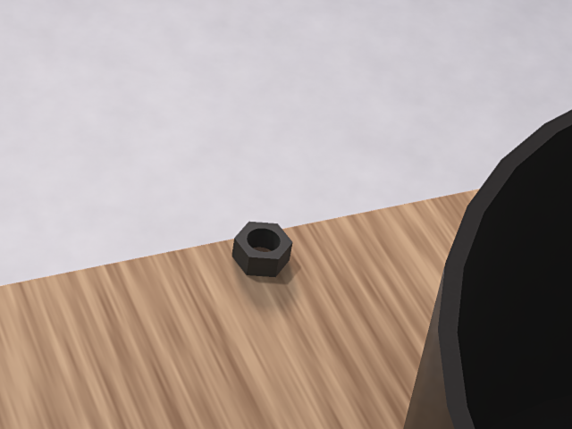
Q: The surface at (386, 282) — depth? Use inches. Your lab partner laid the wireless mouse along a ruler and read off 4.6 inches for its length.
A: Somewhere near 13.6 inches.
